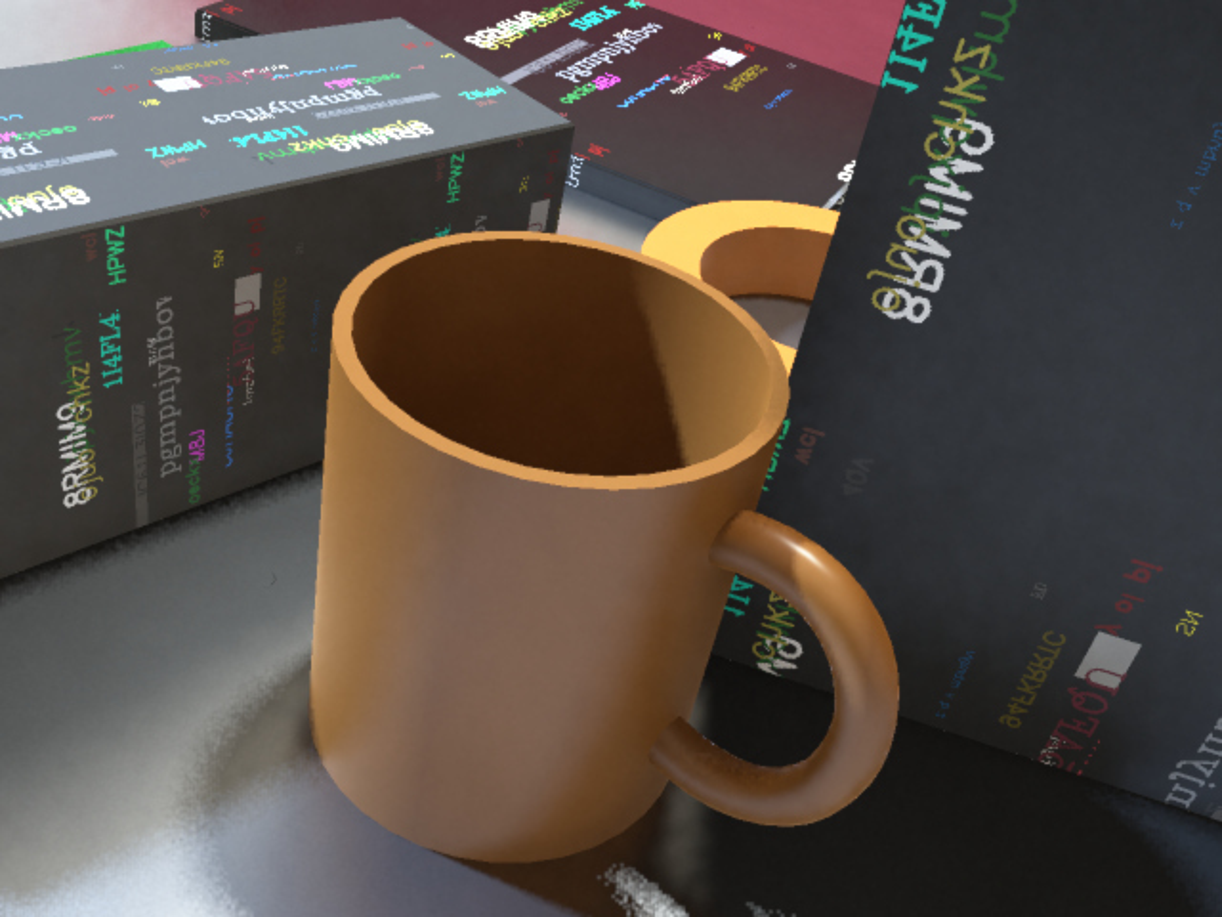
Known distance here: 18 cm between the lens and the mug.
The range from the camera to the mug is 18 cm.
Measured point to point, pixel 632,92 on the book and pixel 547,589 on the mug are 31.9 cm apart.
